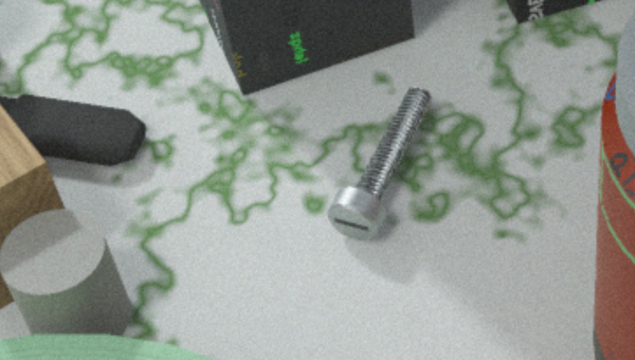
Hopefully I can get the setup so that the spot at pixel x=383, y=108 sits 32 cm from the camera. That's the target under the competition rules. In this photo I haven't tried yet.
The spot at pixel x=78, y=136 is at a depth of 44 cm.
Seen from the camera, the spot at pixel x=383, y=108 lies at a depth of 44 cm.
